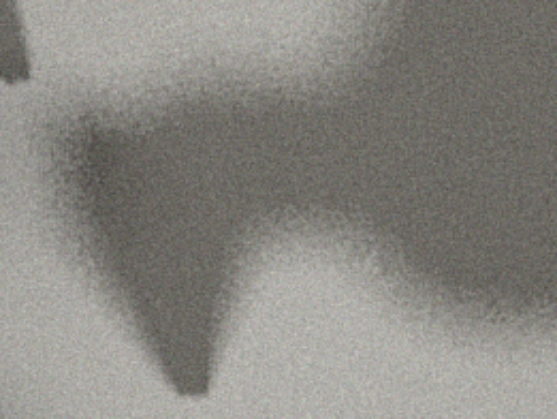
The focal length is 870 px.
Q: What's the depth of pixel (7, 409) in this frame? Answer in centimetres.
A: Its depth is about 16 centimetres.
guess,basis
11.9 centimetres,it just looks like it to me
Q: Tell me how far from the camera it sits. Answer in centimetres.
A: Close to 16 centimetres.
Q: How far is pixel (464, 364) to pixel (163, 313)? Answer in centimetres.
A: About 5.2 centimetres, straight-line.
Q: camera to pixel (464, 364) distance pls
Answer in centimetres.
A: I'd say 14.8 centimetres.
